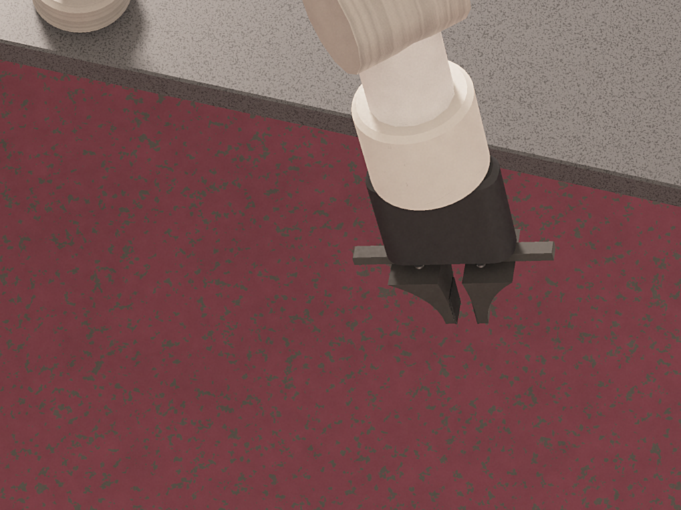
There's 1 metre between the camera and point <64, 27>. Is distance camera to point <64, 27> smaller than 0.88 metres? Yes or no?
No.
